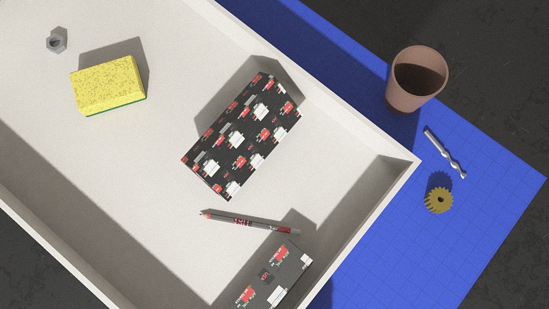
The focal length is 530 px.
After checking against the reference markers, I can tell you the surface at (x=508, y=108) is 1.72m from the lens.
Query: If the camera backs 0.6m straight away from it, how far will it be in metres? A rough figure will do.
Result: 2.32
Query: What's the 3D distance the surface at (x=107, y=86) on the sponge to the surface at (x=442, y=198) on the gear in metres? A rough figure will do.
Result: 0.5
